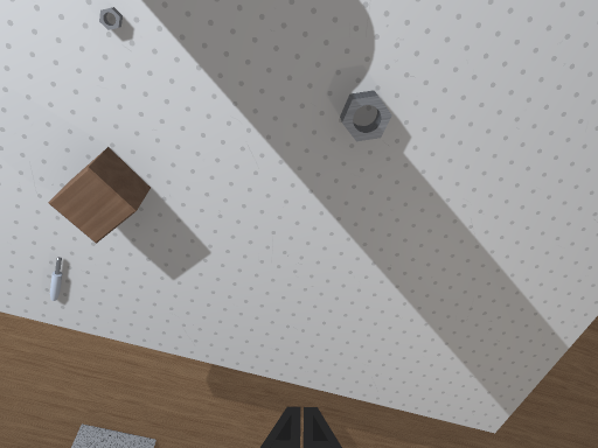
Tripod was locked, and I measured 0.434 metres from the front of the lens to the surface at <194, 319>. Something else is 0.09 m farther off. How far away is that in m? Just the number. 0.524
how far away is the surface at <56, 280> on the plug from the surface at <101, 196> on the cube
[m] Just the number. 0.125
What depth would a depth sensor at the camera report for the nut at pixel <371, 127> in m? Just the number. 0.339
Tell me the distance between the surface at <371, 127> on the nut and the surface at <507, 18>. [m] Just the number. 0.115
